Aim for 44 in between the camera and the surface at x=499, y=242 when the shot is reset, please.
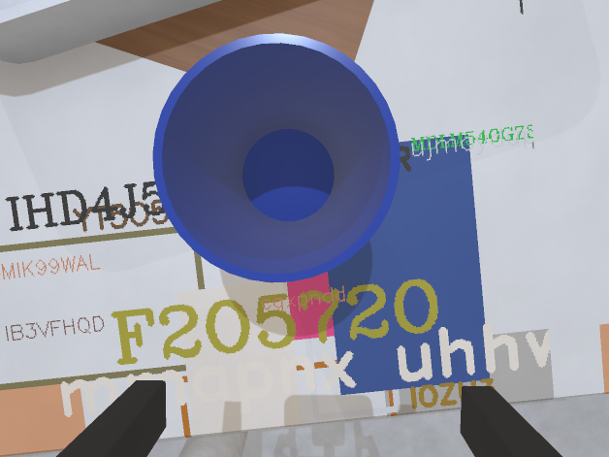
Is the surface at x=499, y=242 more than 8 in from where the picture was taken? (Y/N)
Y.
